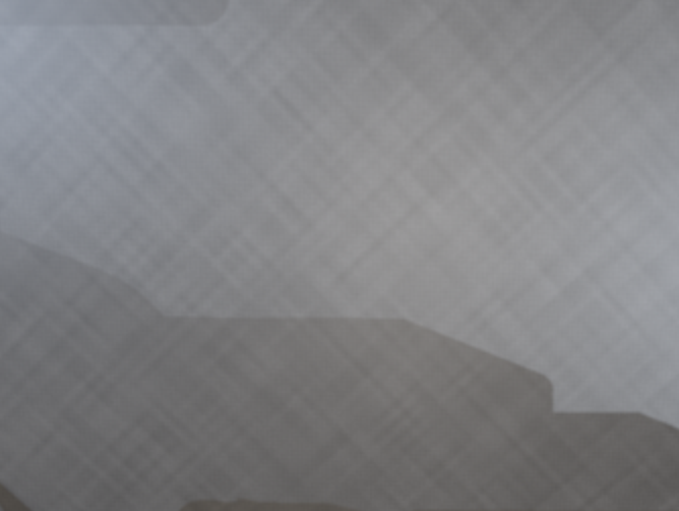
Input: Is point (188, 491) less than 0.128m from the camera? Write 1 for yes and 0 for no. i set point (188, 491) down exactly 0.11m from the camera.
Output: 1
